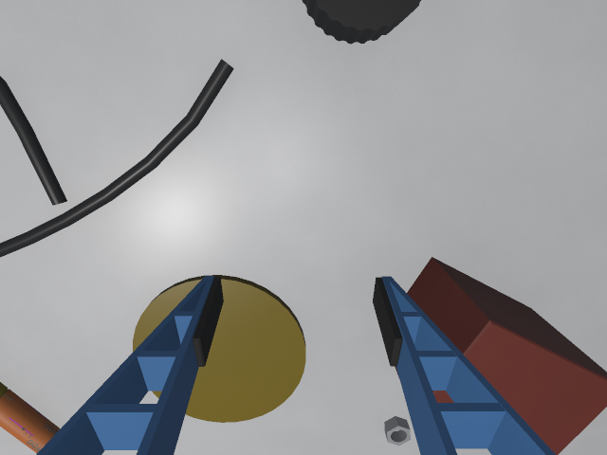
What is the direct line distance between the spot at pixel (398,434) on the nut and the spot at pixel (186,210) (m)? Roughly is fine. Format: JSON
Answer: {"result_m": 0.17}
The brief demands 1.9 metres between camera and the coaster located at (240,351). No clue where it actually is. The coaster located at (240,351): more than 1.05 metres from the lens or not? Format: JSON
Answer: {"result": false}
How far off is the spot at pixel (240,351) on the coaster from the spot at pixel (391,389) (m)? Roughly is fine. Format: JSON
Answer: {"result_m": 0.09}
